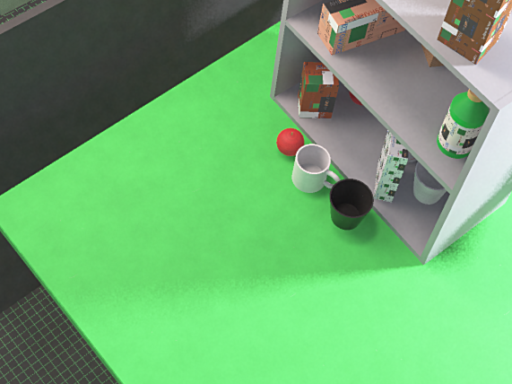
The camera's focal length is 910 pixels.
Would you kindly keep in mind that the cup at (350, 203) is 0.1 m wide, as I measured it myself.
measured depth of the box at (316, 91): 2.1 m
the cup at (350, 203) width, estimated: 0.1 m
